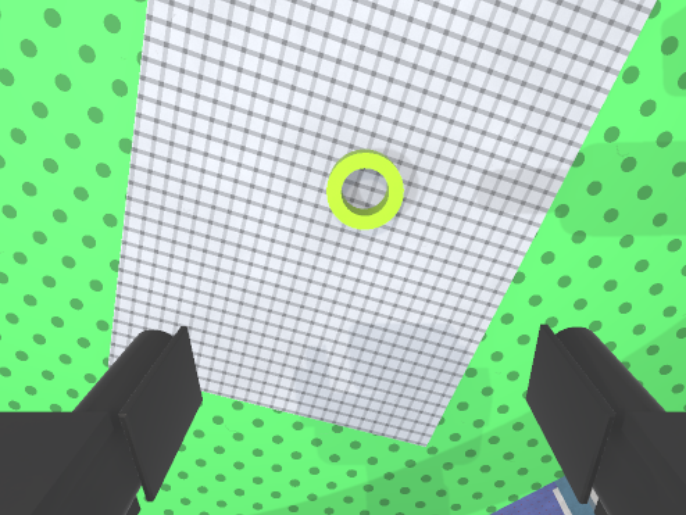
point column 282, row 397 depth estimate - 14.5 inches
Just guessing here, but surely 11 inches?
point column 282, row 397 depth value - 14.5 inches
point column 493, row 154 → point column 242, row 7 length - 7.3 inches
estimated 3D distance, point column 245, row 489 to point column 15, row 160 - 13.6 inches
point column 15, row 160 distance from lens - 11.9 inches
